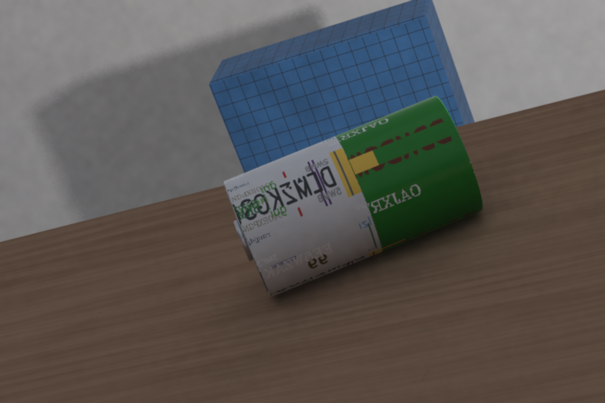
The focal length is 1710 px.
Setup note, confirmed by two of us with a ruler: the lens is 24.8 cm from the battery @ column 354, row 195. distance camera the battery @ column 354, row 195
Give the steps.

Depth: about 24.8 cm (given)
There's nothing to calculate: the depth is 24.8 cm.
